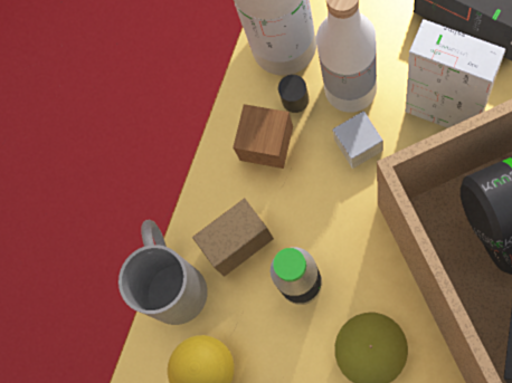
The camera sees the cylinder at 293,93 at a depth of 96.4 cm.
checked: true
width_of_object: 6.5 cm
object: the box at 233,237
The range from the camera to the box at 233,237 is 89.6 cm.
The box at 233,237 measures 6.5 cm across.
